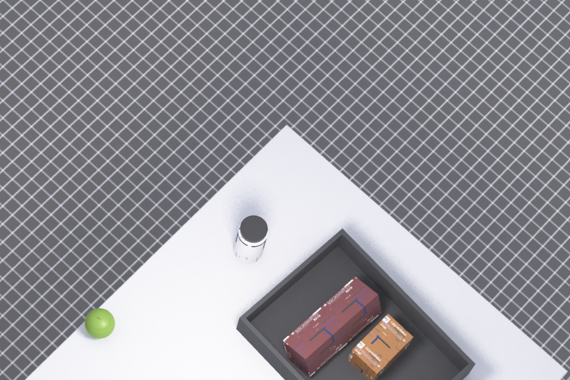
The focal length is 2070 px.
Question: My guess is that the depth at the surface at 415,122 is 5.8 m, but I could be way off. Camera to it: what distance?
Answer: 5.41 m

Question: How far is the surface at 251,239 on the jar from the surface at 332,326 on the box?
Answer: 0.25 m

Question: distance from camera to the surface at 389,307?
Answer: 4.41 m

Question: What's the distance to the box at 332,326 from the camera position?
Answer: 4.29 m

